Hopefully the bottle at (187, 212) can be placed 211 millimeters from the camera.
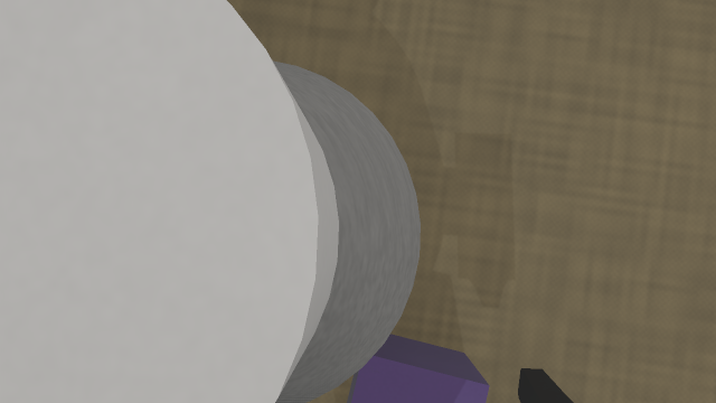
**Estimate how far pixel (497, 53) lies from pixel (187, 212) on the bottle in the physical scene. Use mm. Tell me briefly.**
I get 162 millimeters.

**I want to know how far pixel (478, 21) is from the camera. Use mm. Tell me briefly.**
165 millimeters.

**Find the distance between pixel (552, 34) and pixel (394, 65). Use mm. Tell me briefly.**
Somewhere around 55 millimeters.

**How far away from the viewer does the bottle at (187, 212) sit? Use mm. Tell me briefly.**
Estimated at 21 millimeters.

